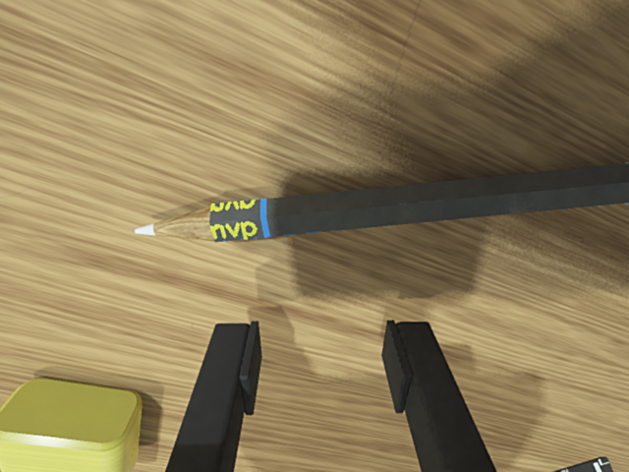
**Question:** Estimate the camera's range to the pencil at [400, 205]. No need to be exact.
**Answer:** 8 centimeters

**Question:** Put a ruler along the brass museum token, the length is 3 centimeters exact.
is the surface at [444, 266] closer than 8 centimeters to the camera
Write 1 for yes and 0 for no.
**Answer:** 0

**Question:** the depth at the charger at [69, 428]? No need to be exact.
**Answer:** 11 centimeters

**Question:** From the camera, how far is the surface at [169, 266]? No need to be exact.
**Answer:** 9 centimeters

